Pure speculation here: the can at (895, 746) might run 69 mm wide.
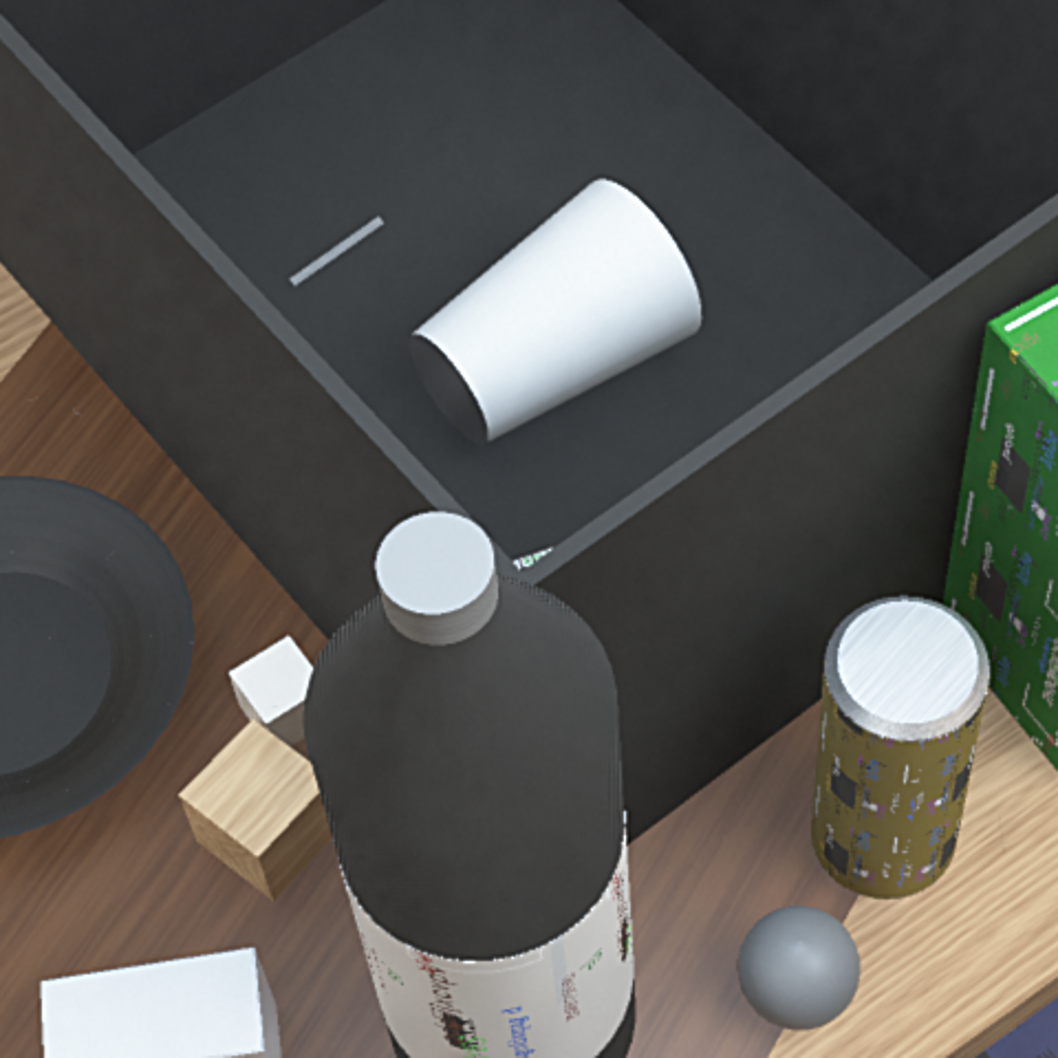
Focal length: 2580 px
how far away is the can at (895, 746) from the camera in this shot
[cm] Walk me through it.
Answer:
Physical span ~ 5.1 cm
Opposite edges: (818, 741), (974, 754)
Span in the image = sqrt((974 - 818)**2 + (754 - 741)**2) = 157 px
Distance from the camera = focal length * physical span / span in the image = 2580 * 5.1 / 157 = 83.8 cm
